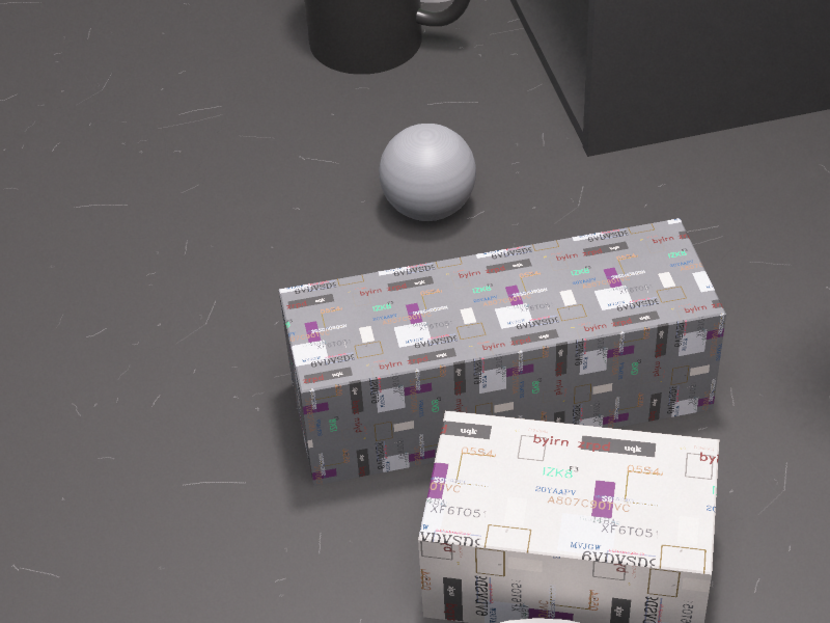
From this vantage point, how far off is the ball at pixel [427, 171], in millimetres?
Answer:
912 mm
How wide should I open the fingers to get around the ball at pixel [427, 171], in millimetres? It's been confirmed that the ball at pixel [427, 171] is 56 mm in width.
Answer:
56 mm
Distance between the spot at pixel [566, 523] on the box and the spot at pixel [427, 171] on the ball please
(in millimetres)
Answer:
269 mm
